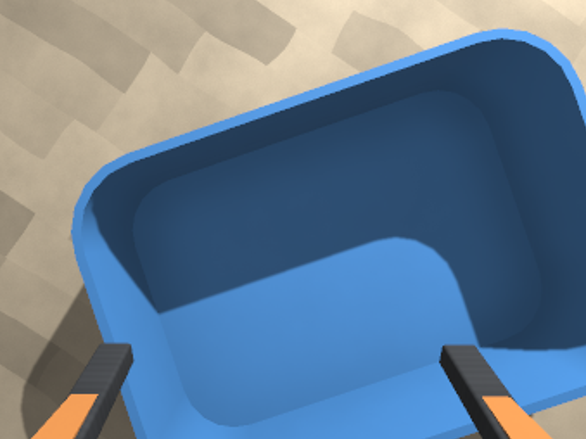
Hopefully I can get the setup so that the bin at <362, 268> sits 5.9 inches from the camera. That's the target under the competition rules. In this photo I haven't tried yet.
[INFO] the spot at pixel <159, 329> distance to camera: 10.6 inches
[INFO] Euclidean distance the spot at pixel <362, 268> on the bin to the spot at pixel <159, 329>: 5.9 inches
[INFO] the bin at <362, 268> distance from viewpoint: 11.2 inches
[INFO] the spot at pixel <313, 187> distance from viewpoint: 11.2 inches
